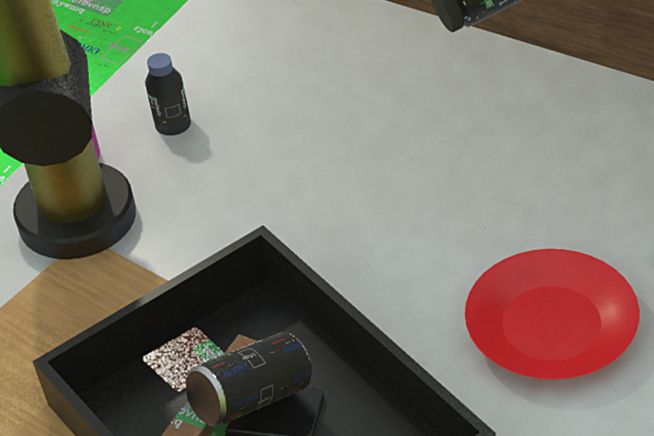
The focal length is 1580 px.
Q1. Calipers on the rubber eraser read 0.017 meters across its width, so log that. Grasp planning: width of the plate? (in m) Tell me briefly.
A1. The true width of the plate is 0.2m.

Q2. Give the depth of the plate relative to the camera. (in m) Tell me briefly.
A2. The camera is separated from the plate by 1.8m.

